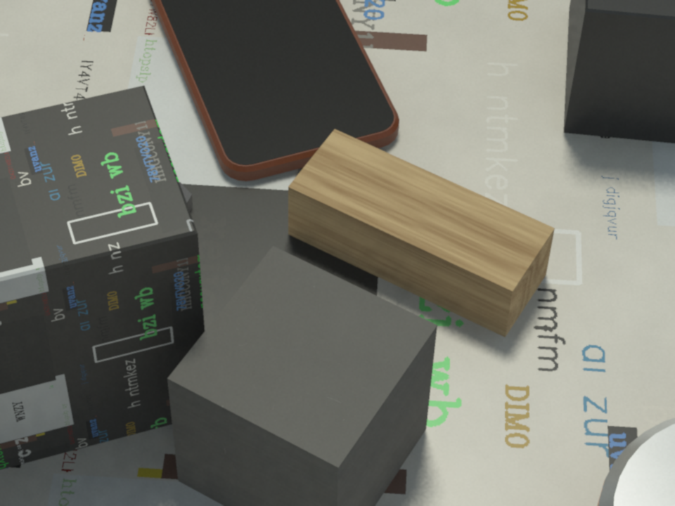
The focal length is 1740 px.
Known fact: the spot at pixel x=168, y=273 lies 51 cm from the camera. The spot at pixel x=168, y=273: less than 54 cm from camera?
Yes

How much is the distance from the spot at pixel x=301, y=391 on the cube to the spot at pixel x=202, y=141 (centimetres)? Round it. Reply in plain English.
17 cm

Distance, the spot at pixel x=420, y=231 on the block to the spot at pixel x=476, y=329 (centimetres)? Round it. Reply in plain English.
It comes to 4 cm.

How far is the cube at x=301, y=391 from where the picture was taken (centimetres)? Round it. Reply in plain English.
The camera is 51 cm from the cube at x=301, y=391.

